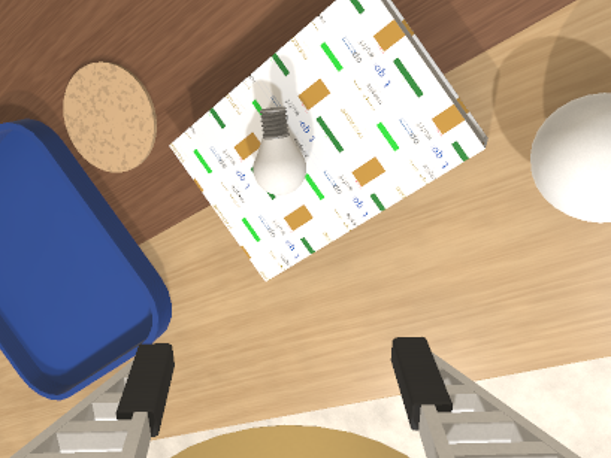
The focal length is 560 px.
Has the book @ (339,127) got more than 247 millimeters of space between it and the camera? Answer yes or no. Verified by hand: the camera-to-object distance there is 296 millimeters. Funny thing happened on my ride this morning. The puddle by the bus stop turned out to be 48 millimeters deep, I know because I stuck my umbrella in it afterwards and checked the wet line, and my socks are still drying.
yes
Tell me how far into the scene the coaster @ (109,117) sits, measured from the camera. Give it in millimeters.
373
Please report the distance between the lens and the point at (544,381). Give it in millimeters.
943
